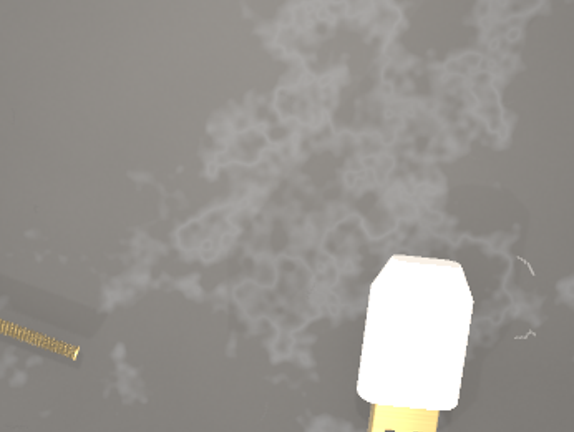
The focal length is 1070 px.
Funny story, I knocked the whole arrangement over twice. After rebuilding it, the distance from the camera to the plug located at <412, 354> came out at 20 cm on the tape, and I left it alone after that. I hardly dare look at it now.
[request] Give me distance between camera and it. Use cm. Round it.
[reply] 20 cm
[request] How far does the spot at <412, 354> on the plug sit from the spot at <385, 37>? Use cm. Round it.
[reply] 6 cm
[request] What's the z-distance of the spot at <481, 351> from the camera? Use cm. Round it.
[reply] 21 cm
